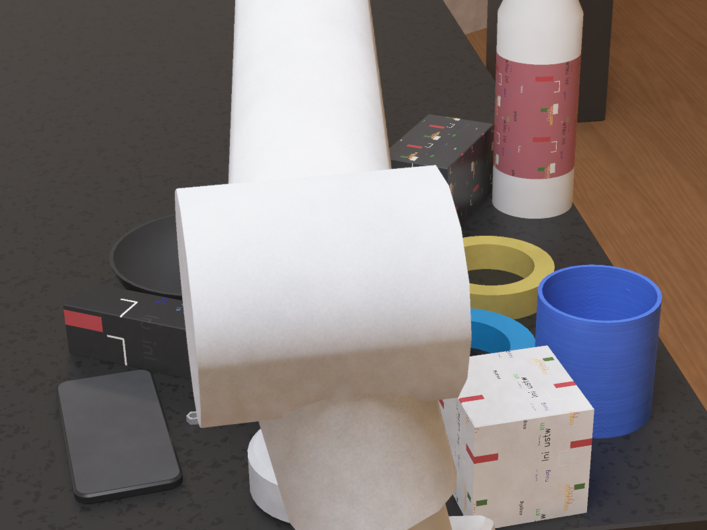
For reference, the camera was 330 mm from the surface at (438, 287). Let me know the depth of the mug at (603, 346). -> 800 mm
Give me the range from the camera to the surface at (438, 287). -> 330 mm
